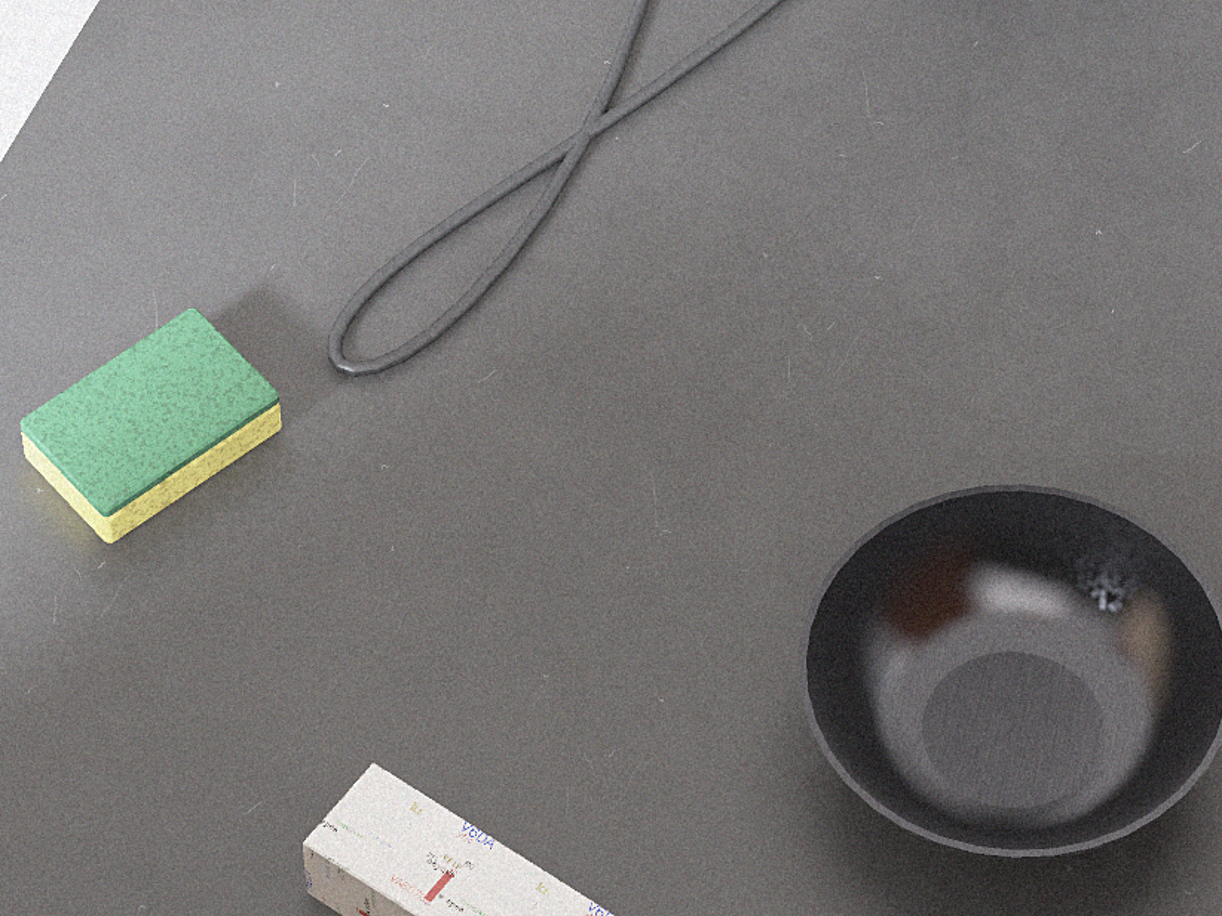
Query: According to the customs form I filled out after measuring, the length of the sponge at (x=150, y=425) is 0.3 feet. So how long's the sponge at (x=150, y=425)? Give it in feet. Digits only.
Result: 0.3
